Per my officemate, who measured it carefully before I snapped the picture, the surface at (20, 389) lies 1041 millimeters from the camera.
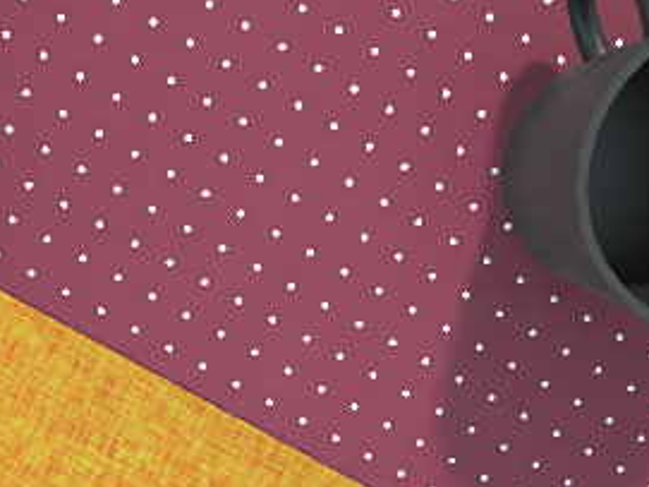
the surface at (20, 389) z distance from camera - 1041 millimeters
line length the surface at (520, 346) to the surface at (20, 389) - 890 millimeters
